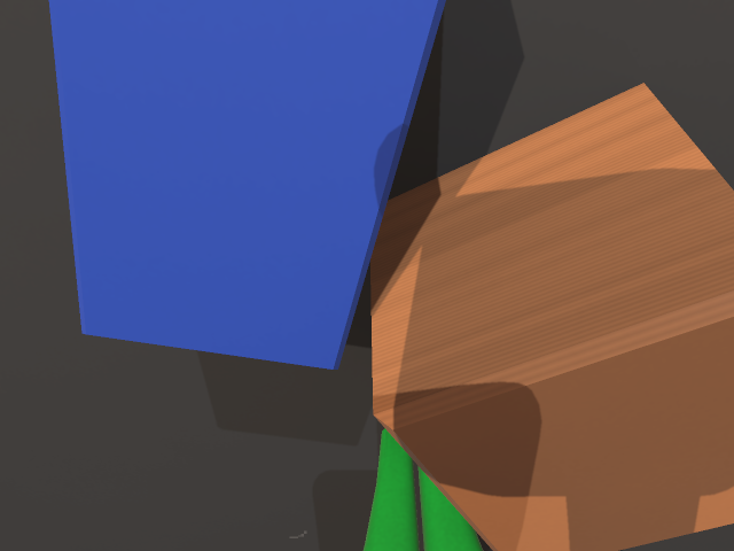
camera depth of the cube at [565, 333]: 2 inches
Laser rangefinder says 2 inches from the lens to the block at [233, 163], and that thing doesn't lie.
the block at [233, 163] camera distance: 2 inches
